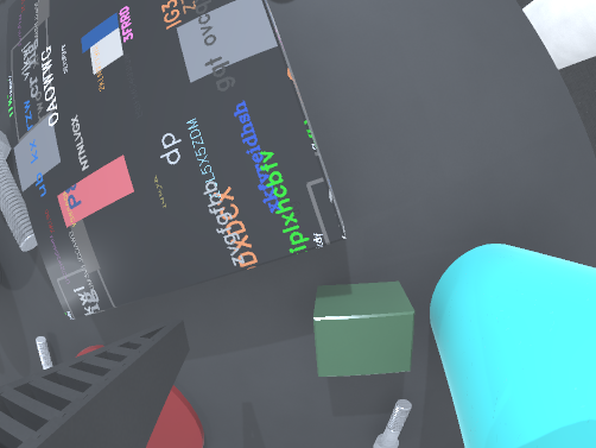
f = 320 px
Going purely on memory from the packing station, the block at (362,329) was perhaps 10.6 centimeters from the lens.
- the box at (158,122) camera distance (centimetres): 9.5
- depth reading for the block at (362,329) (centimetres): 9.7
